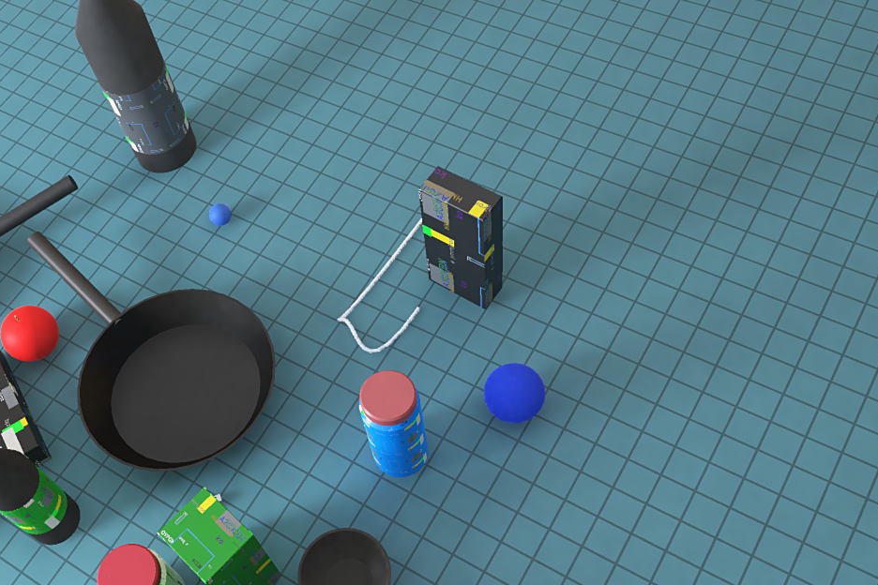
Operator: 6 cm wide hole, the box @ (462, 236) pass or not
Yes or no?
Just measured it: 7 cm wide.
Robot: no
